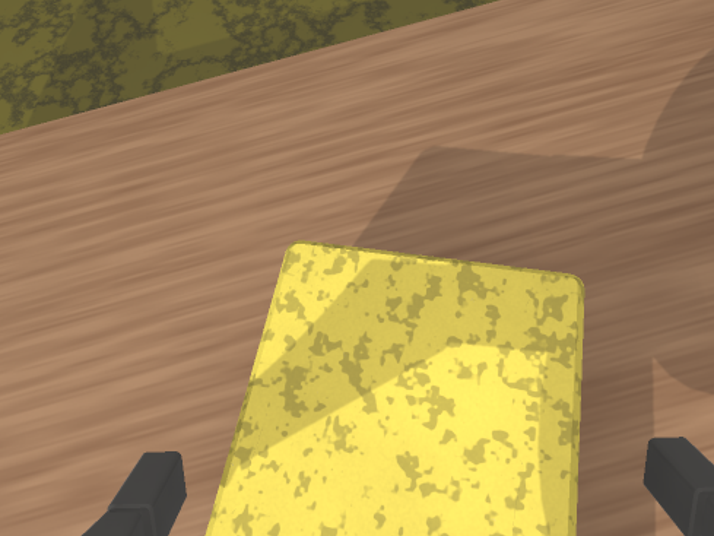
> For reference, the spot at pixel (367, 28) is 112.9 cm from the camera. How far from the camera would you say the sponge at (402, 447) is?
9.5 cm.
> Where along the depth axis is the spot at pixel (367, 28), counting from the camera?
112.9 cm.
